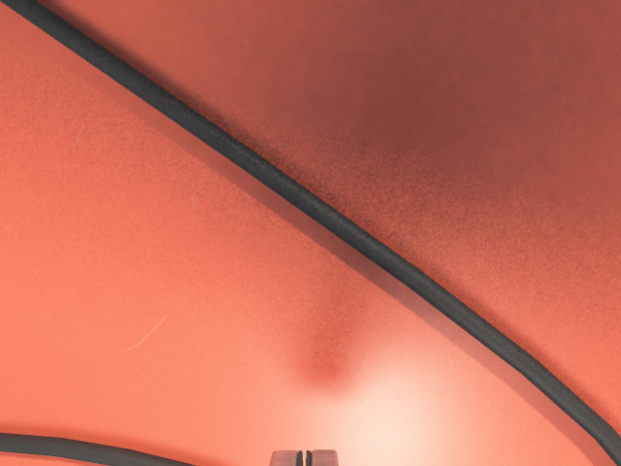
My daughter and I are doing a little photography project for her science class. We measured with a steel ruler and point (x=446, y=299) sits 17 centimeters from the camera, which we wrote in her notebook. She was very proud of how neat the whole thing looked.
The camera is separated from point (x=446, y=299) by 17 centimeters.
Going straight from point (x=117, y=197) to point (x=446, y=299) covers 13 centimeters.
